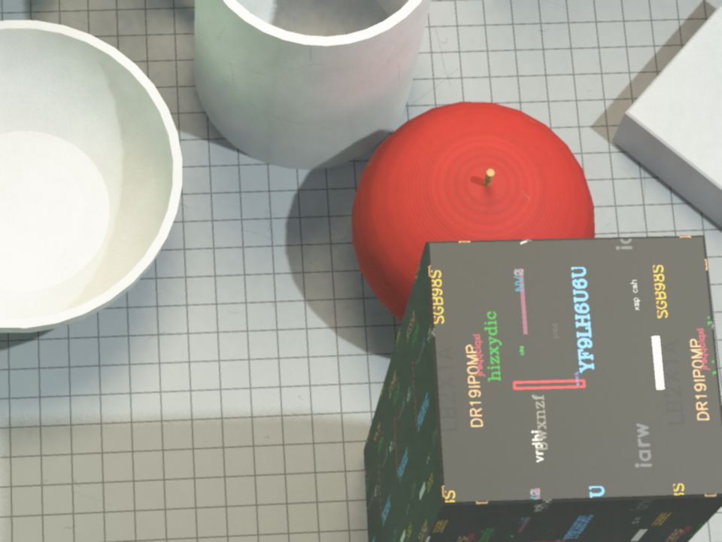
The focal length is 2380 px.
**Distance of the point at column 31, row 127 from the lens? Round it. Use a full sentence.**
The point at column 31, row 127 sits 85cm from the camera.

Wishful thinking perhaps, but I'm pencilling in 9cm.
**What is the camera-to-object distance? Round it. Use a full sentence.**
The camera sees the point at column 31, row 127 at a depth of 85cm.

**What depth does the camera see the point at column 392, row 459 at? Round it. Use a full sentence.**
Along the camera's viewing axis, the point at column 392, row 459 is 72cm out.

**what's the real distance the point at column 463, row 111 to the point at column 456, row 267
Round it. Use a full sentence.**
As the crow flies, the point at column 463, row 111 to the point at column 456, row 267 is 19cm.

